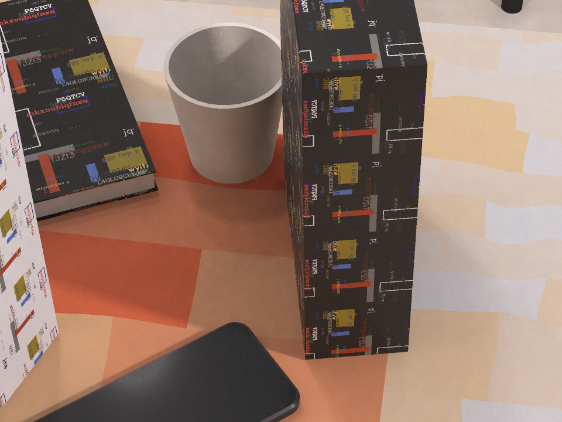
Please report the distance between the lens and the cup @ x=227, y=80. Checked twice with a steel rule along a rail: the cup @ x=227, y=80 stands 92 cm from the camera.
92 cm
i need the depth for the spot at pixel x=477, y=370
~82 cm
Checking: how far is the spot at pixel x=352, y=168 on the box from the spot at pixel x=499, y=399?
~16.4 cm
